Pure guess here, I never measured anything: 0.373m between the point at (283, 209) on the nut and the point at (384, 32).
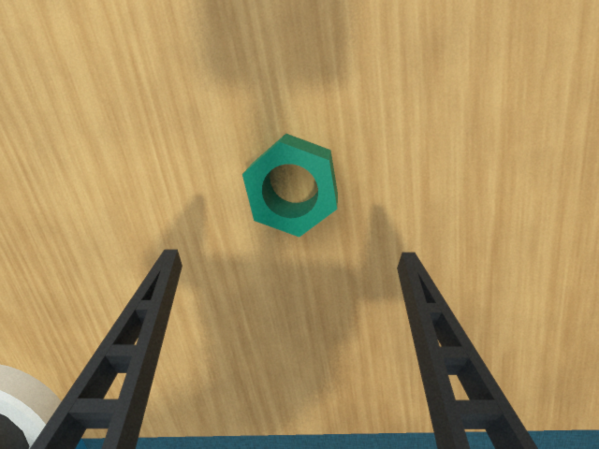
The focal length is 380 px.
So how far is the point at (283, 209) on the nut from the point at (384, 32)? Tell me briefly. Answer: Around 0.087m.
